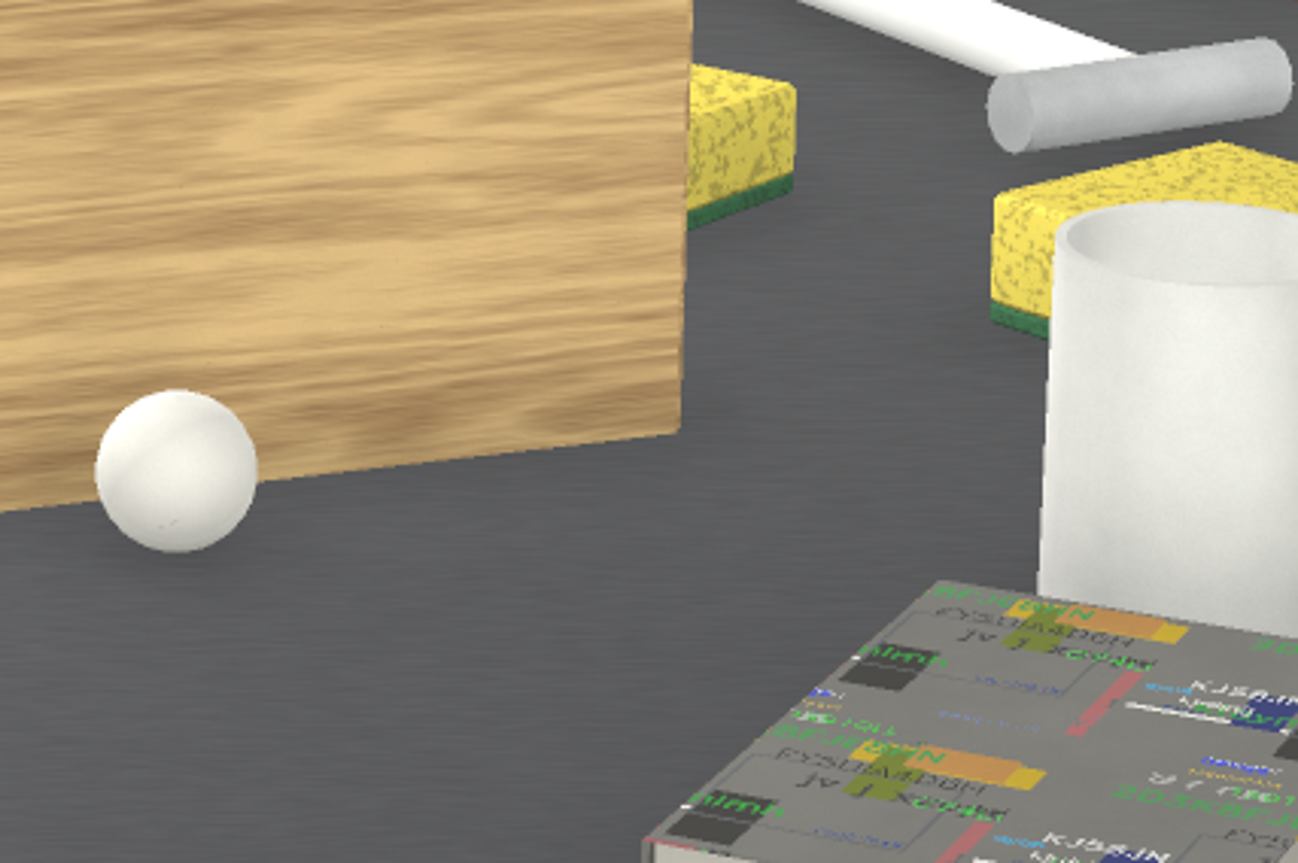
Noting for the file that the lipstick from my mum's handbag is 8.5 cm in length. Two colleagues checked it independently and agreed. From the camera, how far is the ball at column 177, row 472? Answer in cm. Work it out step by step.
Physical size ~ 4.2 cm
Edge pixels: (120, 527), (233, 413)
Size in pixels = sqrt((233 - 120)**2 + (527 - 413)**2) = 161 px
Focal length ~ 5750 px
Distance = focal length * physical size / size in pixels = 5750 * 4.2 / 161 = 150.0 cm
